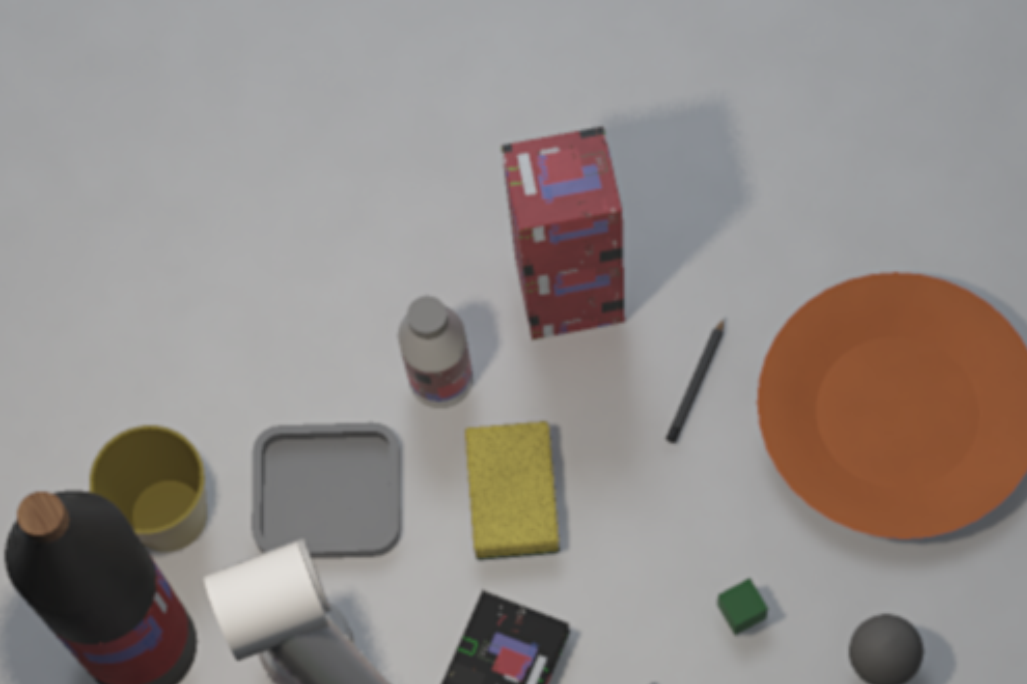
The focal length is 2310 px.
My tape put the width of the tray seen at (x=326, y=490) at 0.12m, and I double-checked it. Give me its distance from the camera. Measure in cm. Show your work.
Actual size ≈ 12.0 cm (your figure)
Edge pixels: (252, 491), (399, 491)
Size in the image = 399 - 252 = 147 px
Distance from the camera = focal length × actual size / size in the image = 2310 × 12.0 / 147 = 188.6 cm
